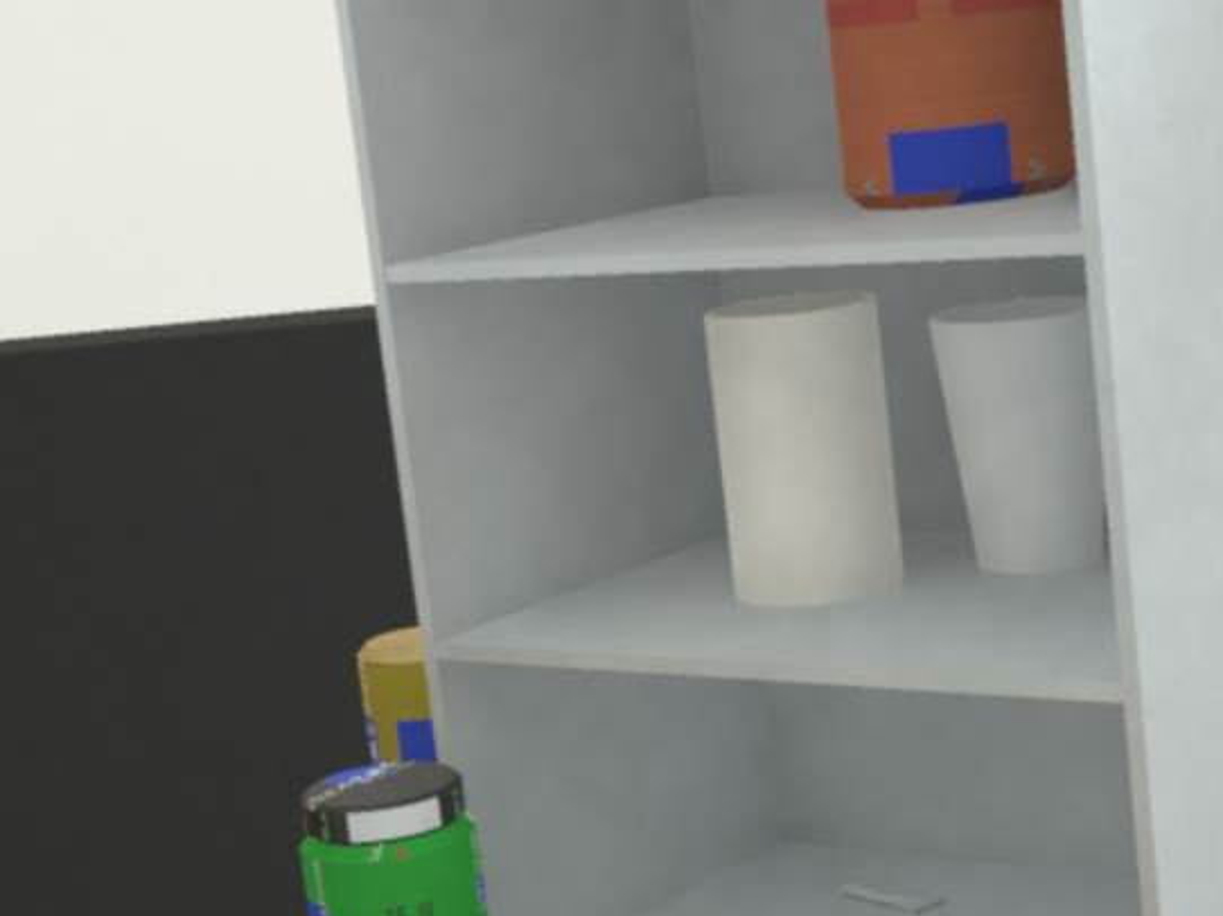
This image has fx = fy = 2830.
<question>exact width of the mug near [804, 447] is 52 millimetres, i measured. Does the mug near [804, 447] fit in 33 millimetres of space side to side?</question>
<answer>No.</answer>
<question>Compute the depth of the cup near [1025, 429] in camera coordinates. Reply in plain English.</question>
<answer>It's 860 millimetres away.</answer>
